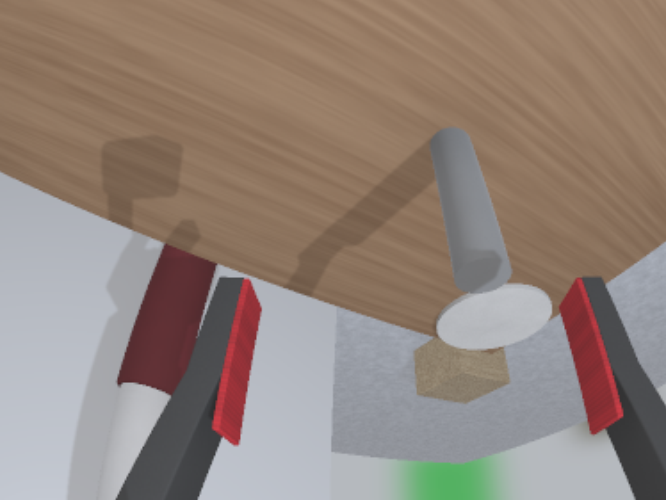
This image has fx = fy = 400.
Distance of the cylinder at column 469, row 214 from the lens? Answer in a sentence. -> Its depth is about 0.136 m.
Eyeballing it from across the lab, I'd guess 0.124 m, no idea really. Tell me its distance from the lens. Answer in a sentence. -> I'd estimate 0.136 m.
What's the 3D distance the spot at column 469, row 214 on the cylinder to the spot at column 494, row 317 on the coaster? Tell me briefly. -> Straight line: 0.185 m.
